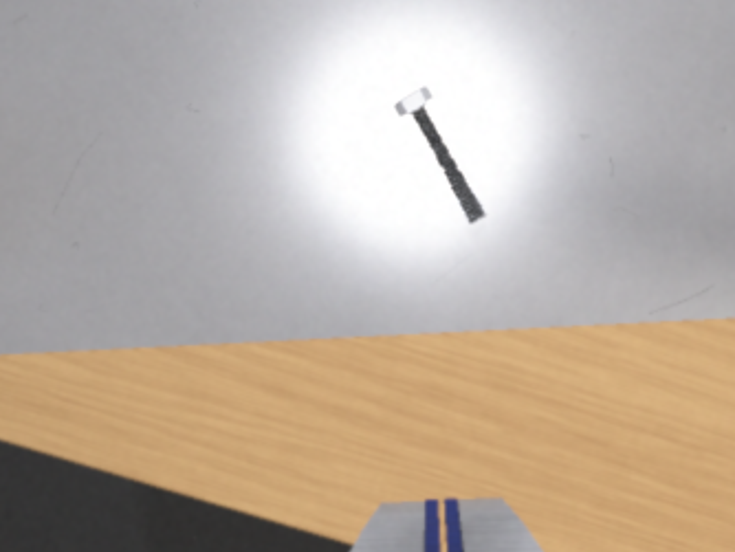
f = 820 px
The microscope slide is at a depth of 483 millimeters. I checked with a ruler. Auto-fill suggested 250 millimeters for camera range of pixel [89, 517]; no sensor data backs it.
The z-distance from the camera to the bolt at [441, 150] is 297 millimeters.
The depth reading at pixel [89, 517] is 1010 millimeters.
